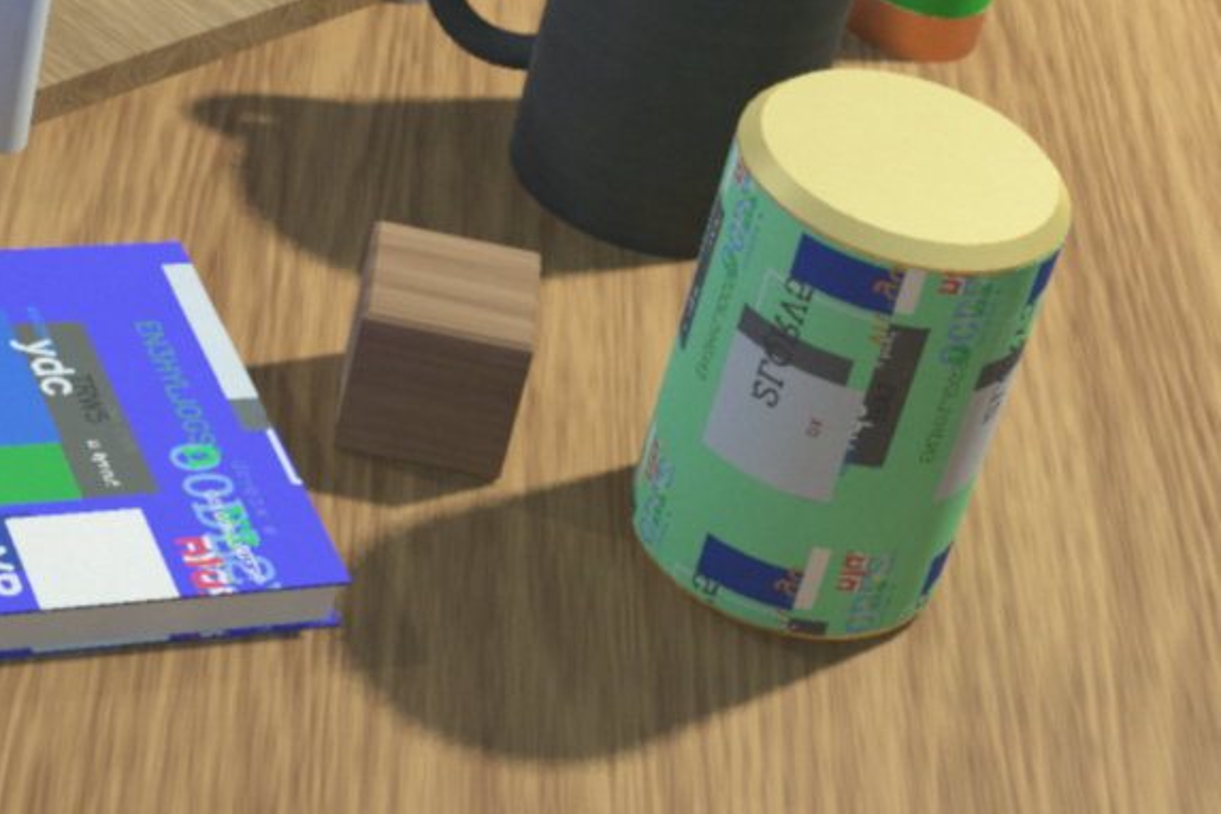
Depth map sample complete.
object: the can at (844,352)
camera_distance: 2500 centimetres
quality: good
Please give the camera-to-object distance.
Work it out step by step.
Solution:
2500 centimetres can't be right, so I'll go by the picture.
Actual size: about 12.6 cm
Edges: (753, 626), (934, 85)
Apparent size = sqrt((934 - 753)^2 + (626 - 85)^2) = 570 px
Focal length: about 3600 px
Distance = focal length * actual size / apparent size = 3600 * 12.6 / 570 = 79.6 cm
